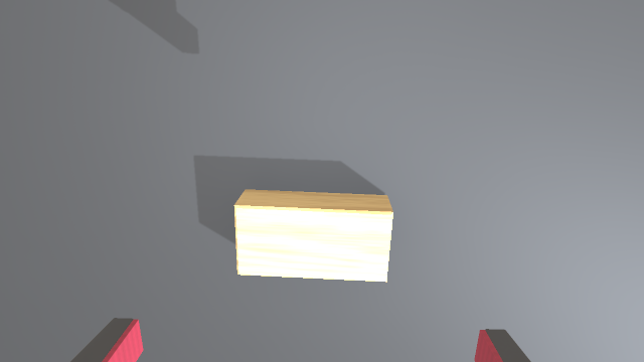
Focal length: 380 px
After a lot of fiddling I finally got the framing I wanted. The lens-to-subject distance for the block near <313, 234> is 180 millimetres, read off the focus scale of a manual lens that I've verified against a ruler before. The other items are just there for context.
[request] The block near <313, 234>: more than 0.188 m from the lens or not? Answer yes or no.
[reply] No.
